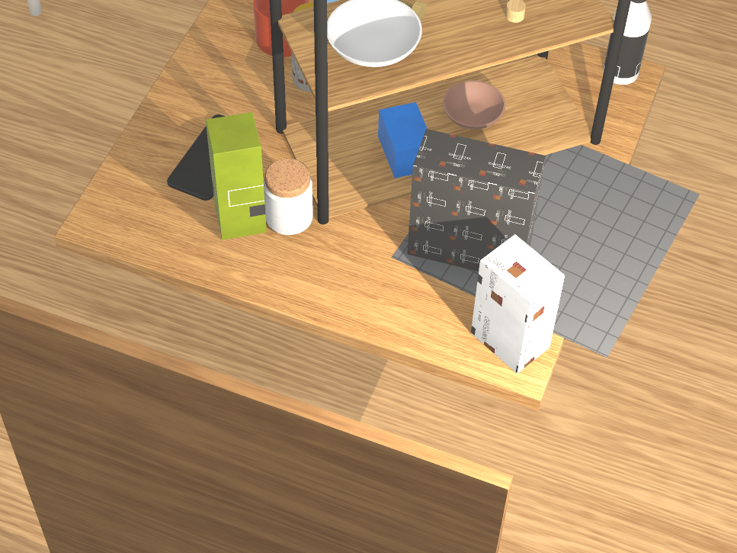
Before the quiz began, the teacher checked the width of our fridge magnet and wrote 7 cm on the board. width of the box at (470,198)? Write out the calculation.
Distance from the camera ≈ 199.1 cm
Endpoints: (412, 191), (534, 218)
Span in the image = √((534 − 412)² + (218 − 191)²) = 125 px
Focal length ≈ 1470 px
Actual span = distance from the camera × span in the image / focal length = 199.1 × 125 / 1470 = 16.9 cm
